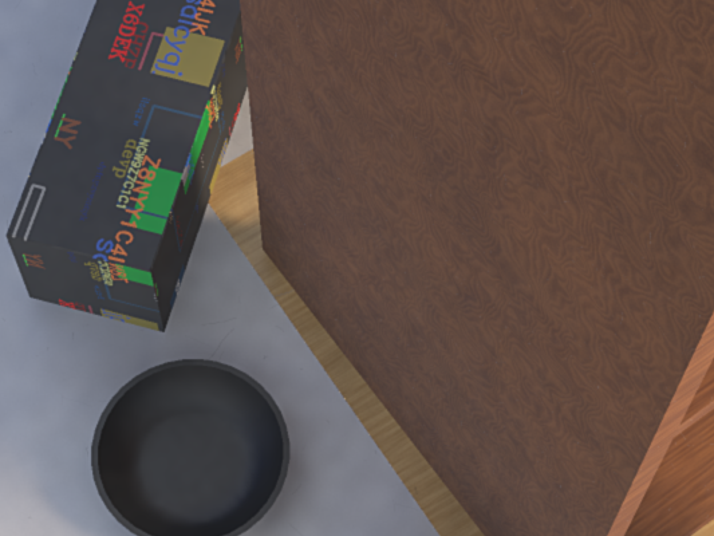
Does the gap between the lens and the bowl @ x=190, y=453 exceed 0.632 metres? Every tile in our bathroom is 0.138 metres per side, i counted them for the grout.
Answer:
Yep
